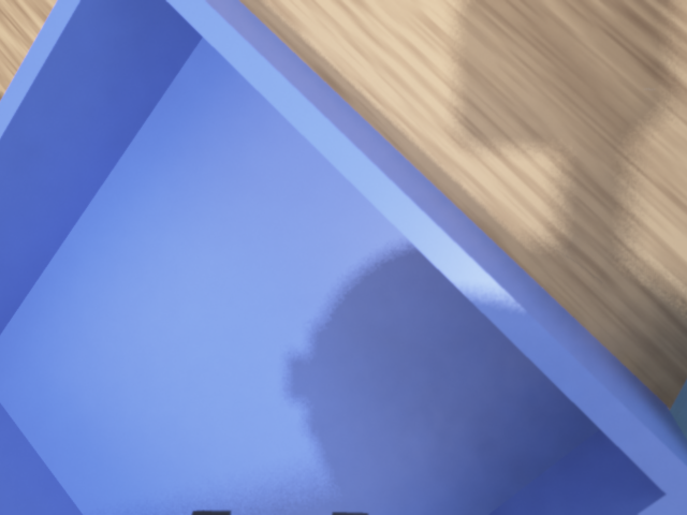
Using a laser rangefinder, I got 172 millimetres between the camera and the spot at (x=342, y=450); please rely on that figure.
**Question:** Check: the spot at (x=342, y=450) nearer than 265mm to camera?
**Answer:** yes

